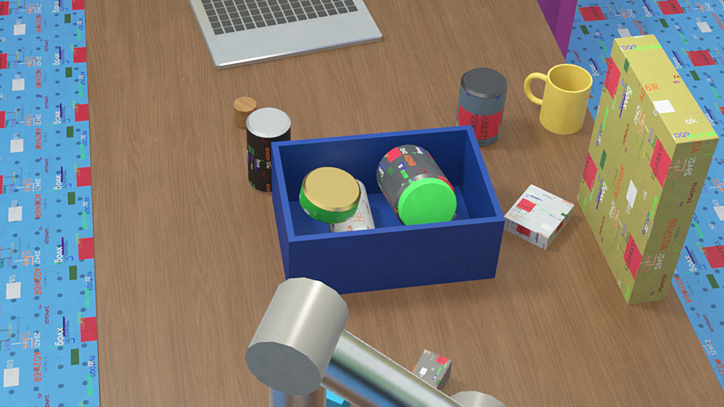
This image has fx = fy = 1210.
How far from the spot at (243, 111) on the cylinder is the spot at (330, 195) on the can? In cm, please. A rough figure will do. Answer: Close to 30 cm.
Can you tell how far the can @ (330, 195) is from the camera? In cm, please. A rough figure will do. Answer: Around 170 cm.
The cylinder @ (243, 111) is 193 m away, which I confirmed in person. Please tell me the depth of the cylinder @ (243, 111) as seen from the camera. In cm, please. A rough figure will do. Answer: 193 m can't be right. It looks like about 193 cm.
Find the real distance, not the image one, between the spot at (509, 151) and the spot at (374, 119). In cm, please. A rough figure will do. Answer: I'd say 23 cm.
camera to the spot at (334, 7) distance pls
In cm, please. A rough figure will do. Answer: Its depth is about 217 cm.
